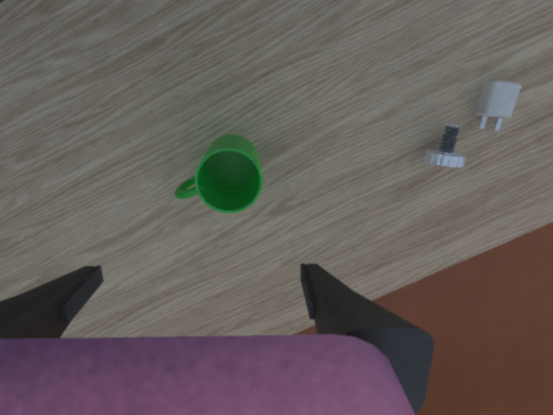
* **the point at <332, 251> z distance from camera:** 51 cm
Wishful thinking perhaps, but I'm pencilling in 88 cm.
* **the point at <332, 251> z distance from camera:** 51 cm
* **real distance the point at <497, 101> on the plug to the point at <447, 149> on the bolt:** 8 cm
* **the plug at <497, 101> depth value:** 43 cm
